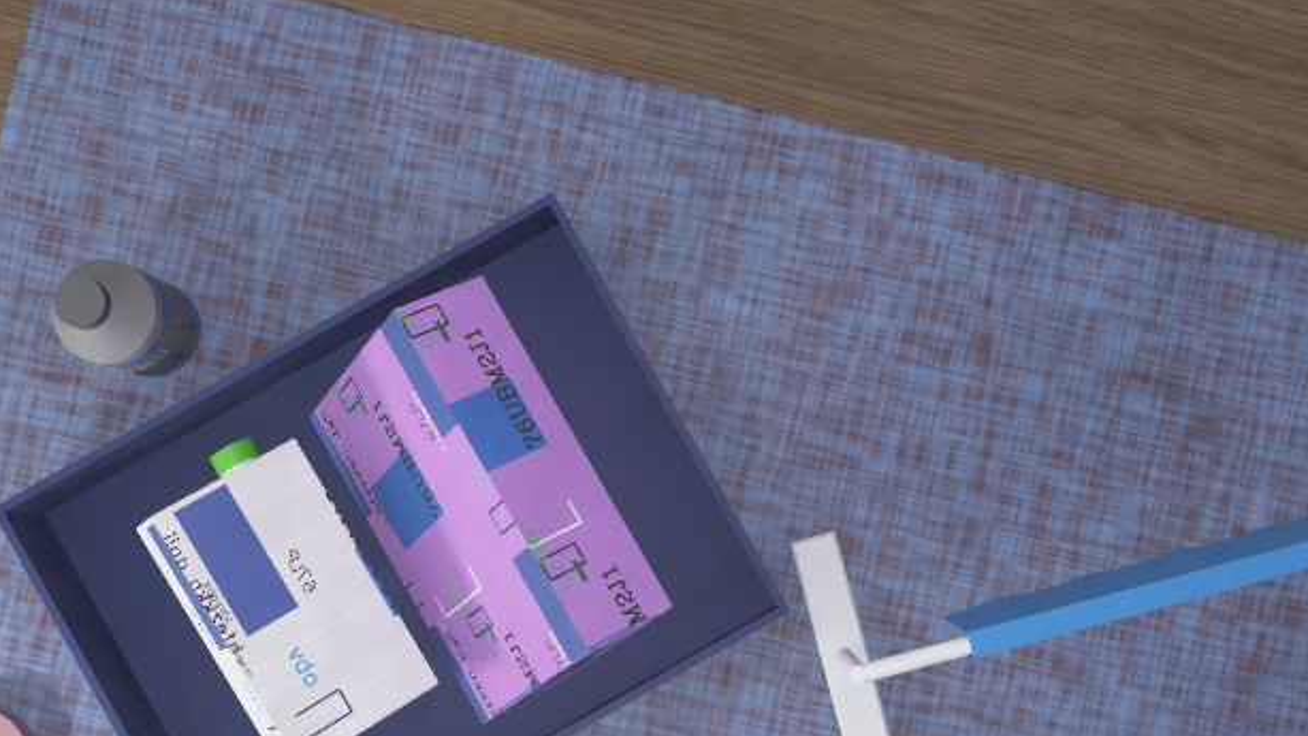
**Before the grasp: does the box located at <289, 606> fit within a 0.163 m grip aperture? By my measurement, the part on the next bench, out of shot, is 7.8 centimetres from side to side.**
yep

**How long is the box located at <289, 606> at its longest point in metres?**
0.169 m

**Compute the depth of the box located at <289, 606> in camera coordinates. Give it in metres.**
1.173 m

